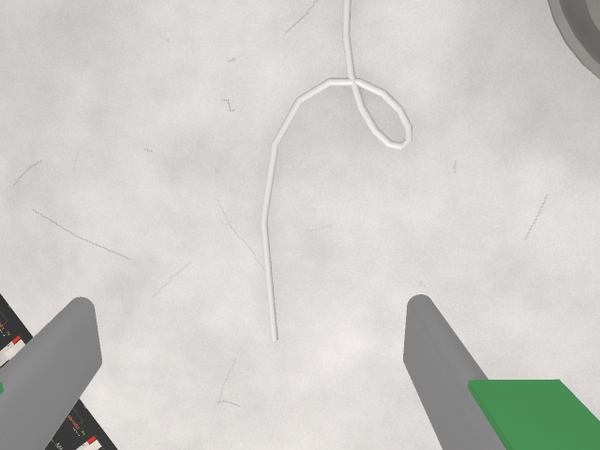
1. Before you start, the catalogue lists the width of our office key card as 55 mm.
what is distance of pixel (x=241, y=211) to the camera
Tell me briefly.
208 mm or so.
